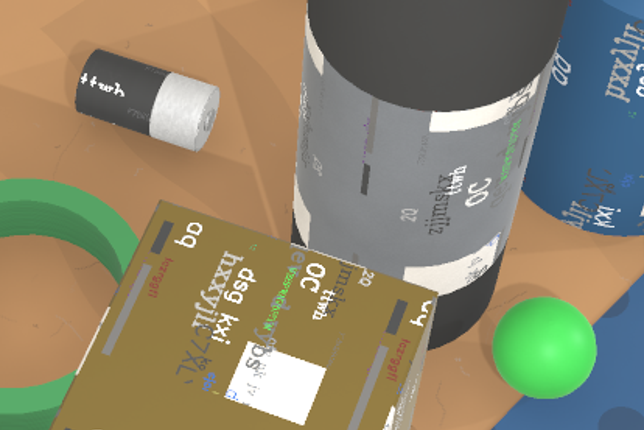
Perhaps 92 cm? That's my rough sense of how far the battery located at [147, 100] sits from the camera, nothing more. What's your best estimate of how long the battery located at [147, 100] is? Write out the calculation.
Depth: about 69.4 cm
Edge pixels: (80, 77), (214, 121)
Apparent size = sqrt((214 - 80)^2 + (121 - 77)^2) = 141 px
Focal length: about 1830 px
Real size = depth * apparent size / focal length = 69.4 * 141 / 1830 = 5.3 cm
